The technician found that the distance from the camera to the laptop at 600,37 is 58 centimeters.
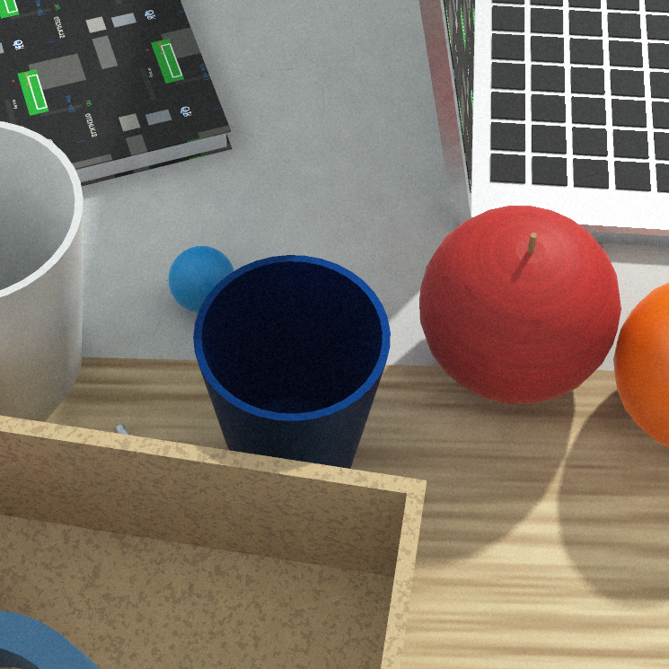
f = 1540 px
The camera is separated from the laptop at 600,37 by 58 centimeters.
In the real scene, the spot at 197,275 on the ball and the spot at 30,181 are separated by 6.5 centimeters, point to point.
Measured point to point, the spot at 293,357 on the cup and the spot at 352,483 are 7.2 centimeters apart.
